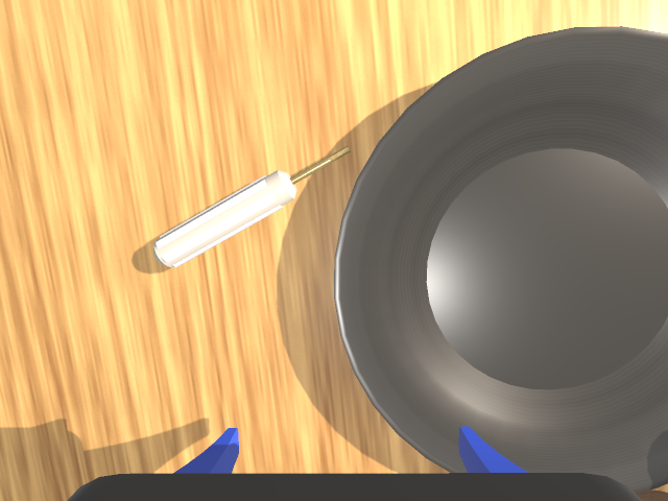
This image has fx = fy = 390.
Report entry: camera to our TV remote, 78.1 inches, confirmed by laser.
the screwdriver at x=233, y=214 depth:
7.2 inches.
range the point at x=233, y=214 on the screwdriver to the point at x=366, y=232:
2.4 inches.
